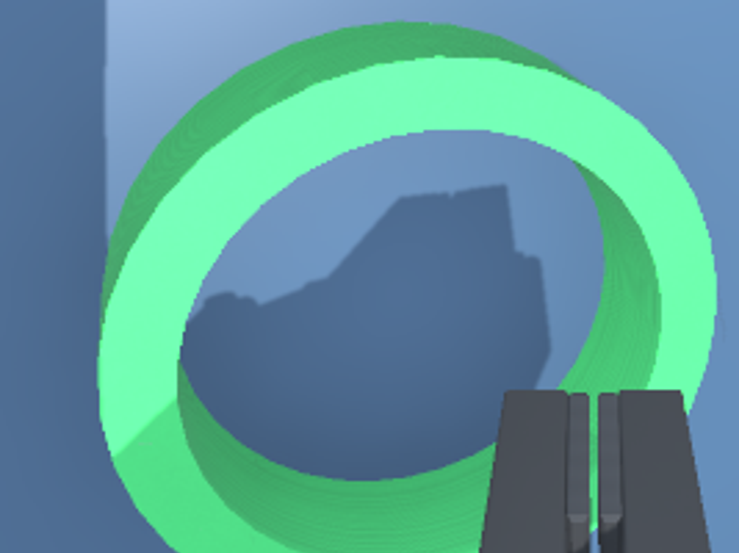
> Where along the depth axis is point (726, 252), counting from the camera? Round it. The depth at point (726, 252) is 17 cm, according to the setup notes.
17 cm.
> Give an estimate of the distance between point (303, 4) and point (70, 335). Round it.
About 6 cm.
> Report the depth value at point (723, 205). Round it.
About 17 cm.
